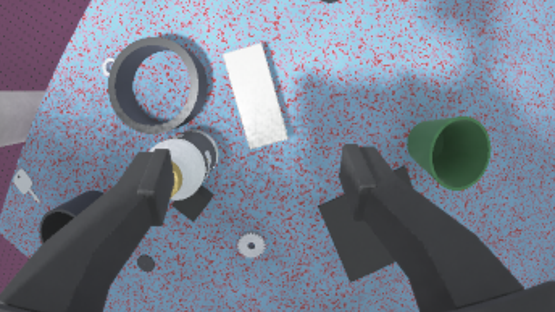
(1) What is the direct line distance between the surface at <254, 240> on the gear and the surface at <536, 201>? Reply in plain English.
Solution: Around 37.3 centimeters.
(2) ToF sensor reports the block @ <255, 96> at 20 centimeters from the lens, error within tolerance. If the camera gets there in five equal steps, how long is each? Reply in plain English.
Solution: That comes to 4 centimeters.
